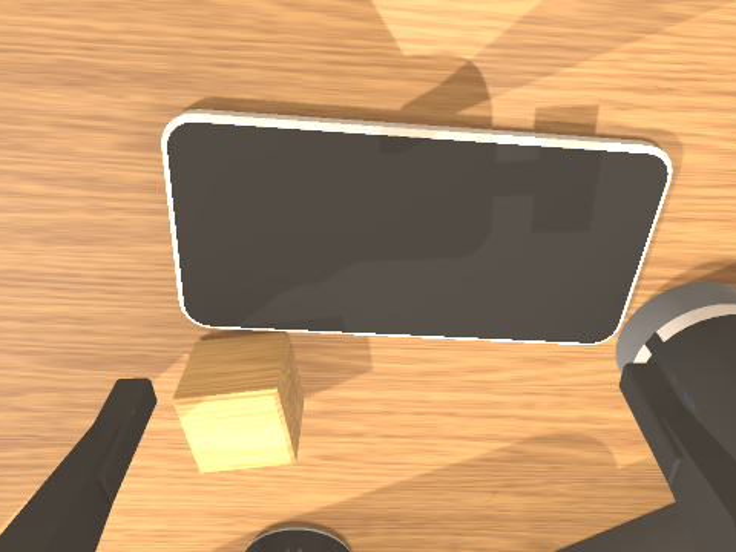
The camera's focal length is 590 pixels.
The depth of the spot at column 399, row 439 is 249 millimetres.
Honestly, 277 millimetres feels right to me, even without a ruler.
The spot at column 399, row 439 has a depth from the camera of 249 millimetres.
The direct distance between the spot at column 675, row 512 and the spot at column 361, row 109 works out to 232 millimetres.
